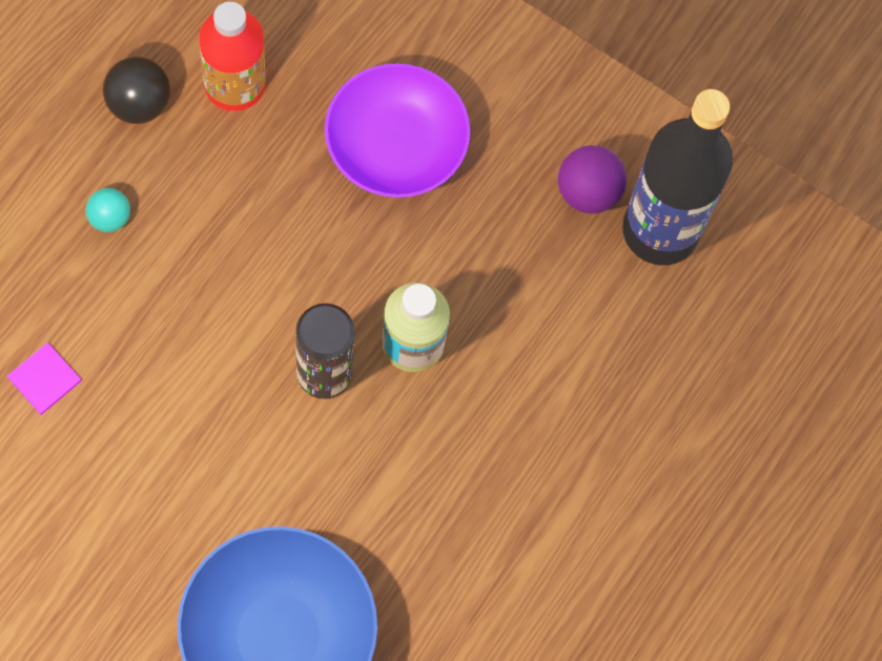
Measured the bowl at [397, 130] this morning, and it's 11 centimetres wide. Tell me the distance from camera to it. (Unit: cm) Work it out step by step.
True size = 11.0 cm (as stated)
Opposite edges: (325, 130), (469, 130)
Size in the image = 469 - 325 = 144 px
Focal length ≈ 2230 px
Distance = focal length · true size / size in the image = 2230 · 11.0 / 144 = 170.3 cm
